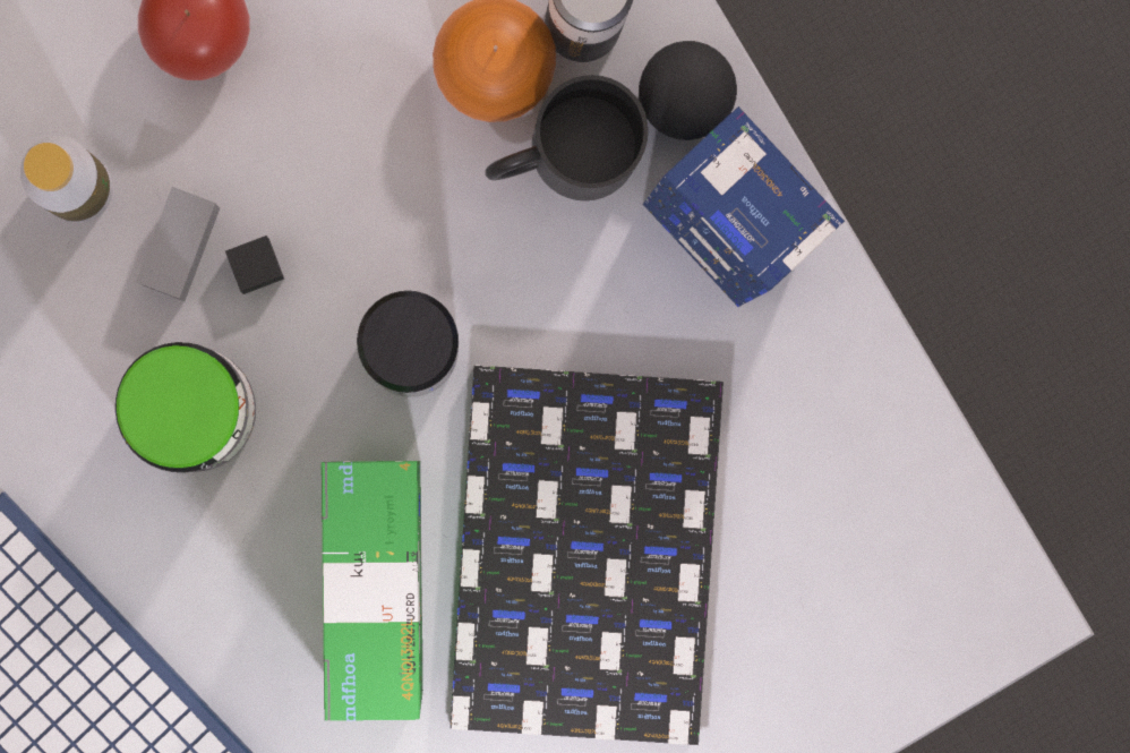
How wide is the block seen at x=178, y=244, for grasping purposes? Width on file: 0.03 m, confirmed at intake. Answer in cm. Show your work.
Actual size = 3.0 cm (from the question)
Answer: 3.0 cm
